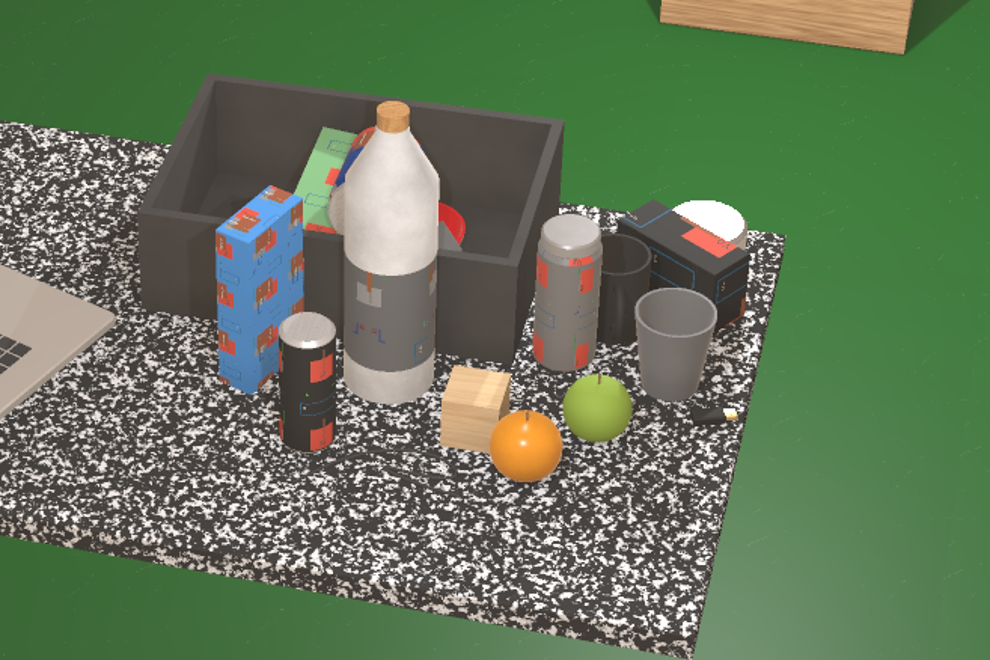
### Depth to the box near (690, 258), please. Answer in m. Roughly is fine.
2.8

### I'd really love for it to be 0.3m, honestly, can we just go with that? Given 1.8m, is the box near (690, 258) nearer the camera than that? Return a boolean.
false

